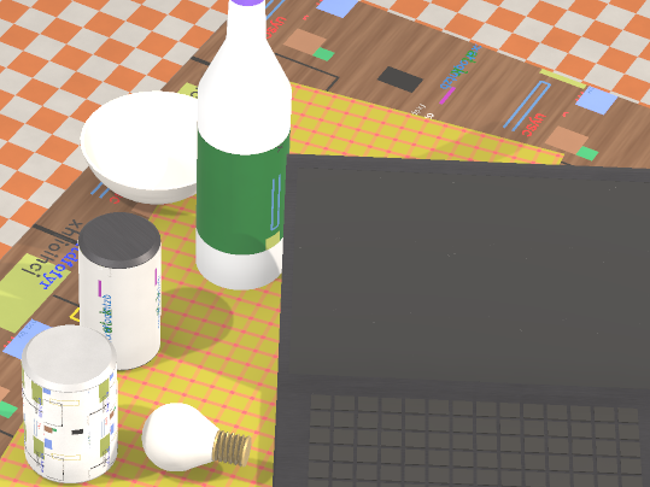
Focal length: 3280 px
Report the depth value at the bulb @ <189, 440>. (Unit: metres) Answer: 2.57 m.
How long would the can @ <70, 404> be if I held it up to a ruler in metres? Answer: 0.13 m.
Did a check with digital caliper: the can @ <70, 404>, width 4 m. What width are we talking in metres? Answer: That 4 m doesn't fit this picture. I'd estimate 0.07 m.
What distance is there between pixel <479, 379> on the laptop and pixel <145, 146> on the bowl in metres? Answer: 0.41 m.
